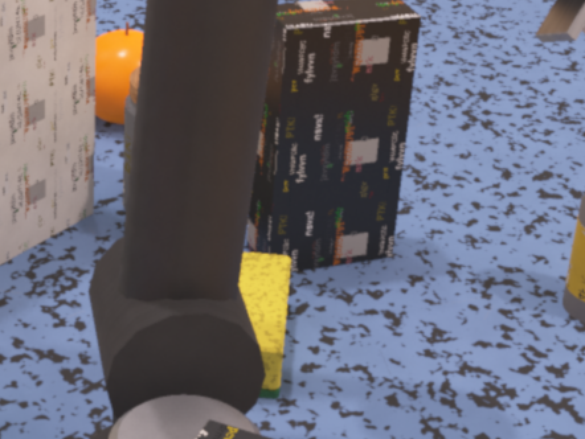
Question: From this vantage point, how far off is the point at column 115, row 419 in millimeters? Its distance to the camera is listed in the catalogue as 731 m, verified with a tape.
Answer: That 731 m doesn't fit this picture. I'd estimate 731 millimetres.

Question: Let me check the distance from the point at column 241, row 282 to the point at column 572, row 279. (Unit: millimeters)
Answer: About 212 millimetres, straight-line.

